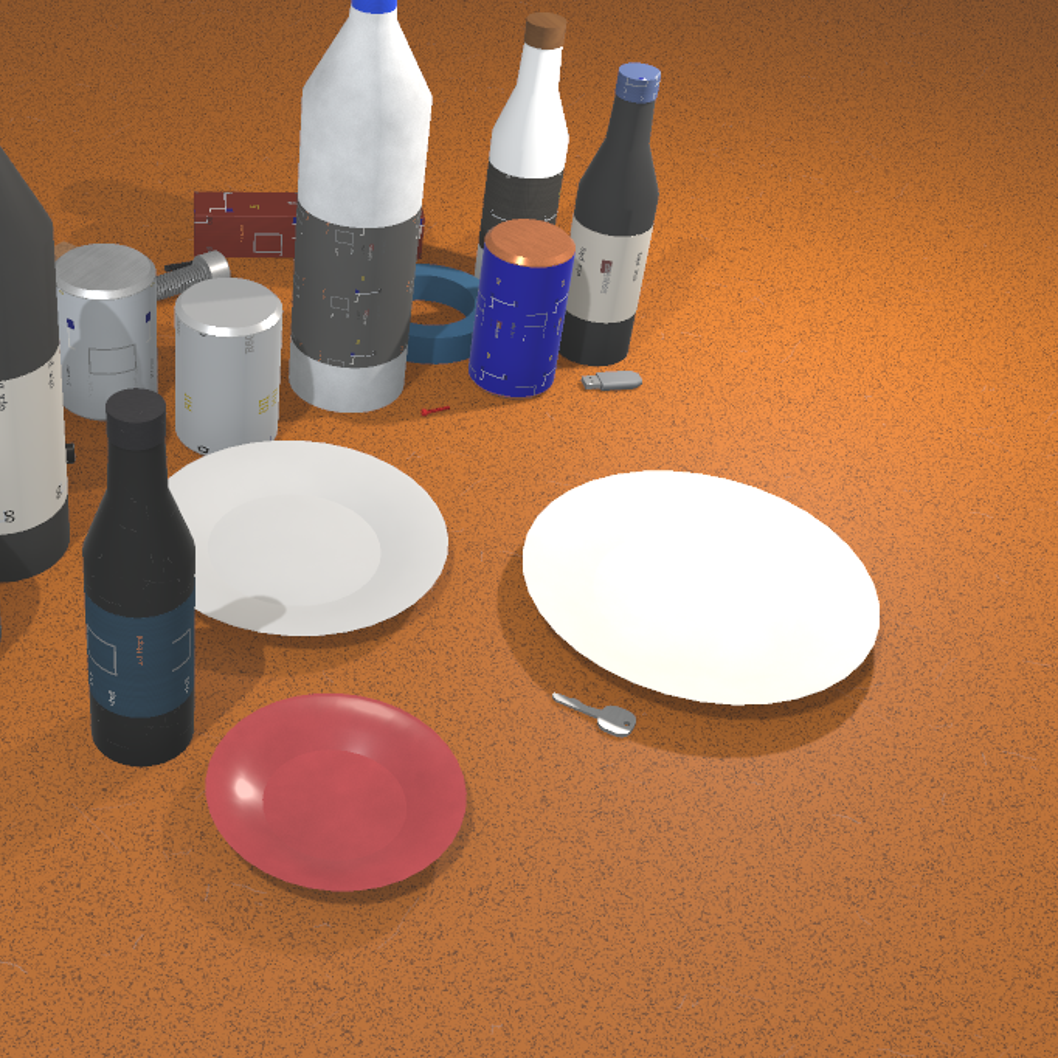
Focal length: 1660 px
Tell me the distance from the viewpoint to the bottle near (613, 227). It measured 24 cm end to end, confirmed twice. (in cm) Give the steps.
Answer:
Actual size = 24.0 cm (from the question)
Opposite edges: (585, 365), (642, 65)
Apparent size = sqrt((642 - 585)^2 + (365 - 65)^2) = 305 px
Depth = focal length * actual size / apparent size = 1660 * 24.0 / 305 = 130.6 cm
